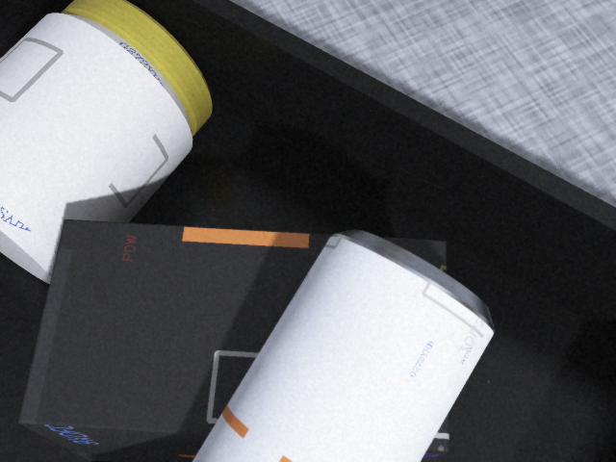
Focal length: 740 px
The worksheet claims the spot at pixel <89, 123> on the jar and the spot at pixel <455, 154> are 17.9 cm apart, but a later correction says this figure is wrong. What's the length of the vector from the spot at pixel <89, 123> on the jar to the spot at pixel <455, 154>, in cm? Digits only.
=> 13.5
